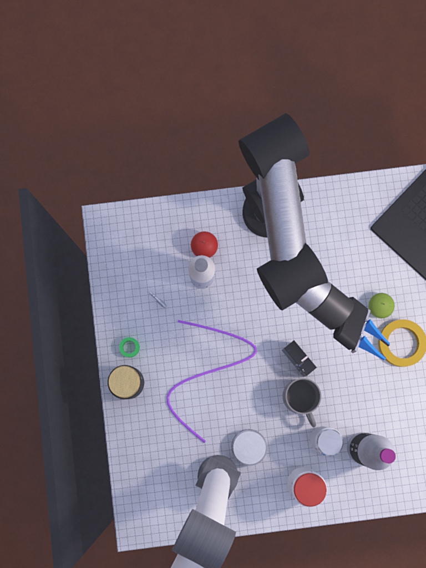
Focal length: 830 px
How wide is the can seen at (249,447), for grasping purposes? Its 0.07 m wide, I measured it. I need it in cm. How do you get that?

Actual size: about 7.0 cm (your figure)
Answer: 7.0 cm
